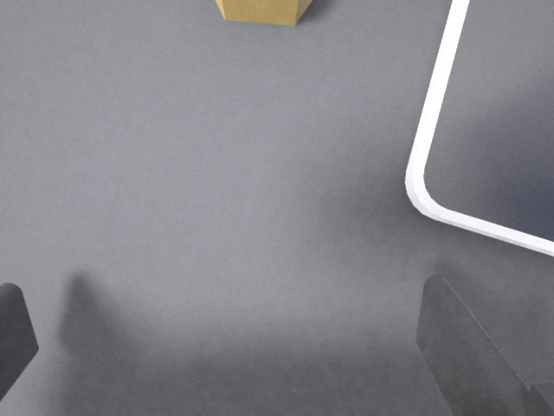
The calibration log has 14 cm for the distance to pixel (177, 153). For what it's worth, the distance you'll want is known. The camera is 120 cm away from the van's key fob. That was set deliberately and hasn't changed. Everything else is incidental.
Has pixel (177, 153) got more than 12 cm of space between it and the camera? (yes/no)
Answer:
yes
